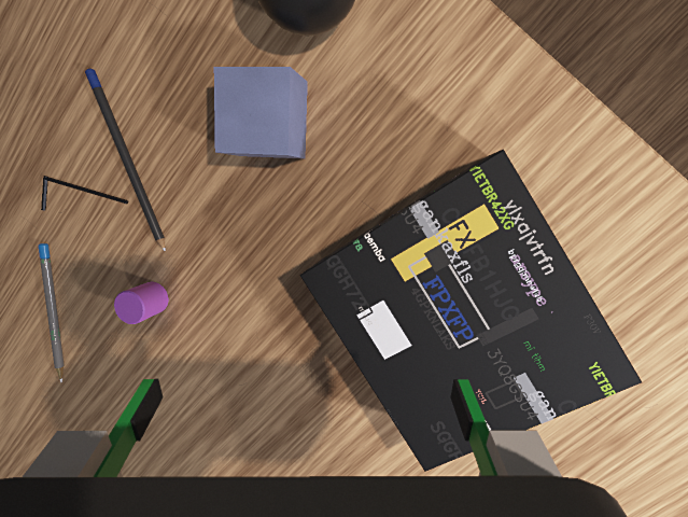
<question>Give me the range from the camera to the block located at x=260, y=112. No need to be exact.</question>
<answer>25 cm.</answer>
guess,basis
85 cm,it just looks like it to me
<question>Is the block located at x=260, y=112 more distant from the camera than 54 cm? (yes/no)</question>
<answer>No.</answer>
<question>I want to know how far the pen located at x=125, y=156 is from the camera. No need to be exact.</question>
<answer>31 cm.</answer>
